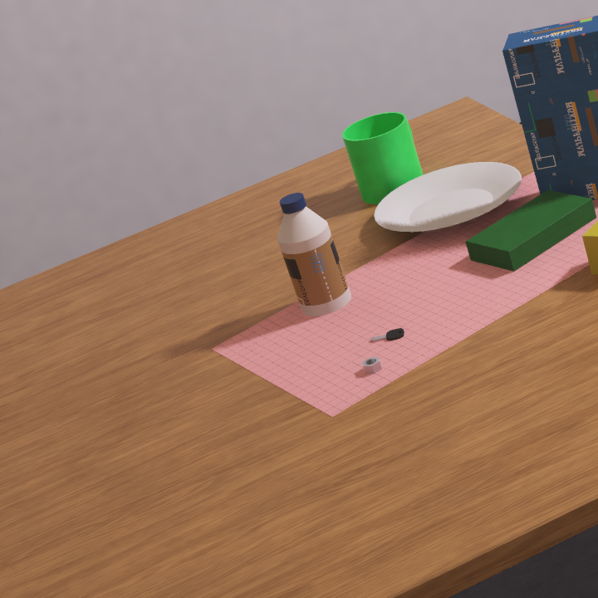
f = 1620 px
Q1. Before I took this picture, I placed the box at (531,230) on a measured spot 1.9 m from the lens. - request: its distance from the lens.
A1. 1.9 m.

